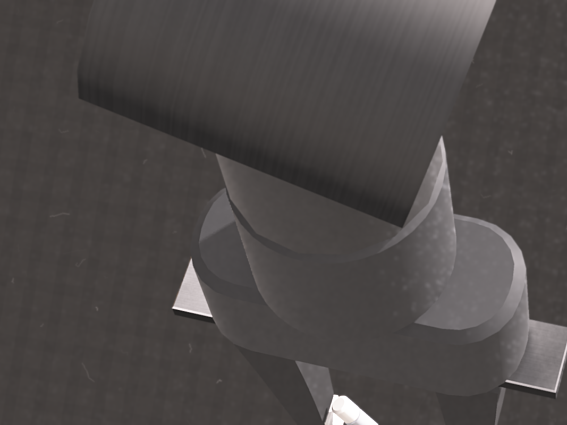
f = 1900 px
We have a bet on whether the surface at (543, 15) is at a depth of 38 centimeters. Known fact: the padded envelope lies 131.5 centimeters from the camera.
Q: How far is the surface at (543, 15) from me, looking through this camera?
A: 157.7 centimeters
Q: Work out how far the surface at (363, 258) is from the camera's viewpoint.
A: 52.6 centimeters
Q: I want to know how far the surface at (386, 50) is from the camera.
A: 43.8 centimeters
